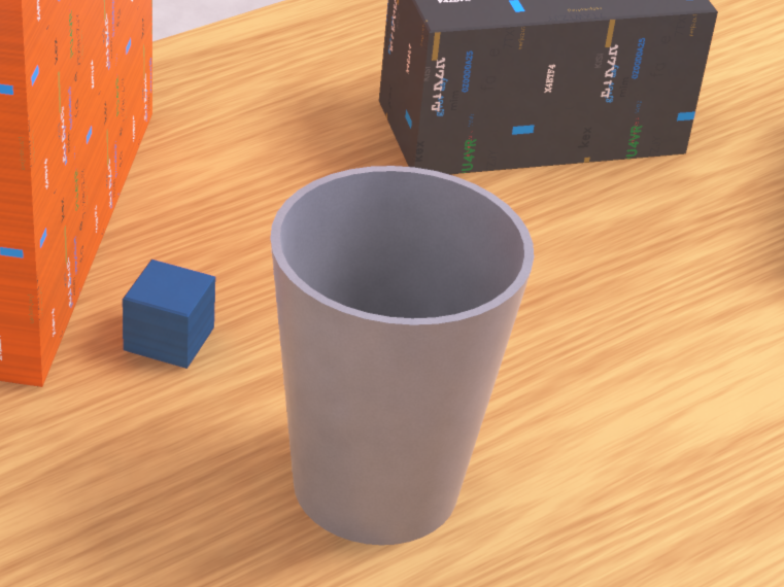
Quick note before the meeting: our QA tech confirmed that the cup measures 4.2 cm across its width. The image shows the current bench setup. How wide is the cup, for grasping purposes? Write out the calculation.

Real span ≈ 4.2 cm (as stated)
No estimate is needed, so the answer is 4.2 cm.
